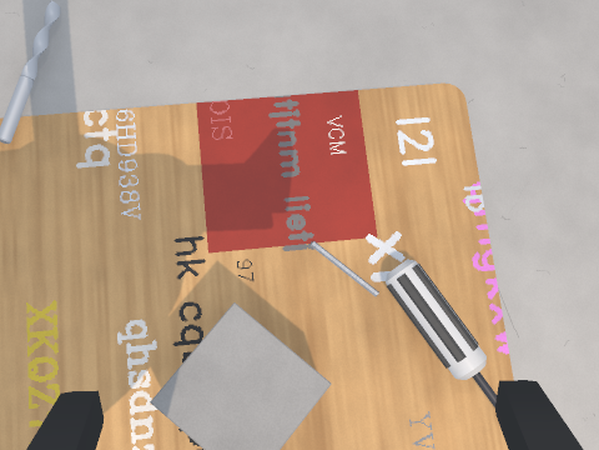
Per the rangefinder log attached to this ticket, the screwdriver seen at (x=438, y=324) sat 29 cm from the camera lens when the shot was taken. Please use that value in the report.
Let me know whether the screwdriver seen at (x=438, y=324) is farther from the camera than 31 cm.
no
